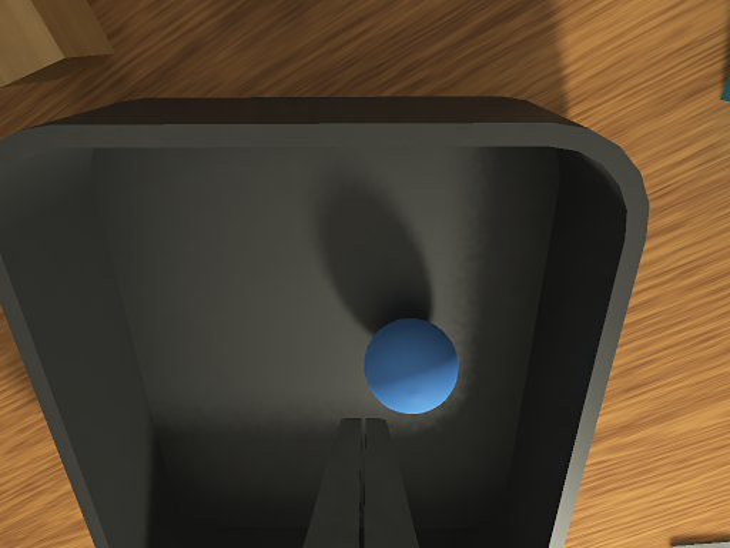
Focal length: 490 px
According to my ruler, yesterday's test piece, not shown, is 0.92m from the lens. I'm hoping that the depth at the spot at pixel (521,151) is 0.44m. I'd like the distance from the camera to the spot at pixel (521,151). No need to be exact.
0.2m.

